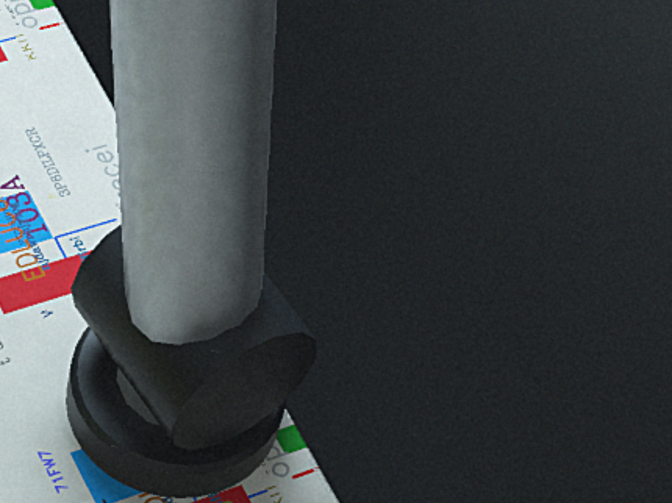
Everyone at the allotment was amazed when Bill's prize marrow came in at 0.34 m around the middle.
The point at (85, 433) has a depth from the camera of 1.3 m.
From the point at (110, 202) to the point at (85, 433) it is 0.2 m.
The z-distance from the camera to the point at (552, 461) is 1.8 m.
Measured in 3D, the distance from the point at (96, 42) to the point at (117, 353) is 1.2 m.
